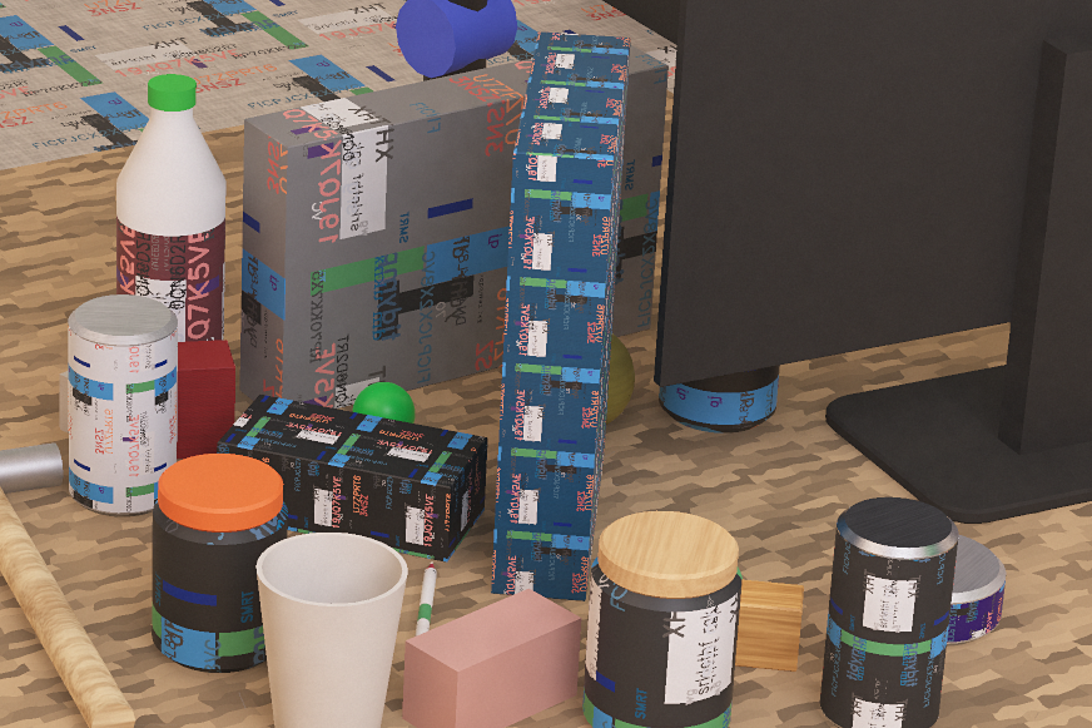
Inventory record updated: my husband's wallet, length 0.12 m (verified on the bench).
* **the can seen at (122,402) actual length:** 0.13 m
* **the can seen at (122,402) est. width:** 0.06 m
